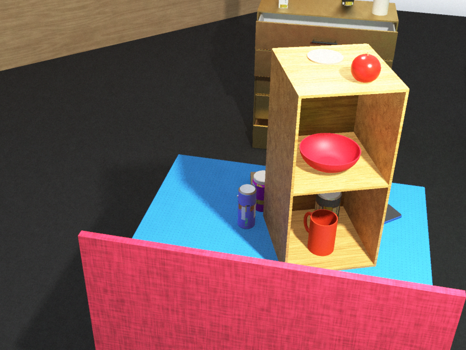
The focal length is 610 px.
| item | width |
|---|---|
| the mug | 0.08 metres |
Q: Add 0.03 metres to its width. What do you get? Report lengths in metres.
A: 0.11
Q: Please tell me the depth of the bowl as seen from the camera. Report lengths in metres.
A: 1.74
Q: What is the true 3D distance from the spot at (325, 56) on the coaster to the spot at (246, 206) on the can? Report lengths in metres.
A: 0.53
